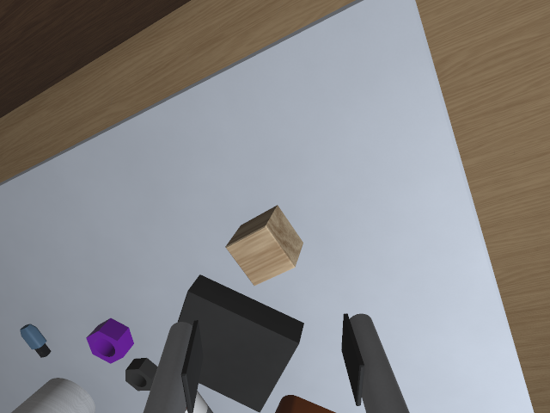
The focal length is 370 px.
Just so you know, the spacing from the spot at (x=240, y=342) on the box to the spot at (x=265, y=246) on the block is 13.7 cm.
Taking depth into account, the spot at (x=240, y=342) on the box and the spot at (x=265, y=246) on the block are 13.7 cm apart.
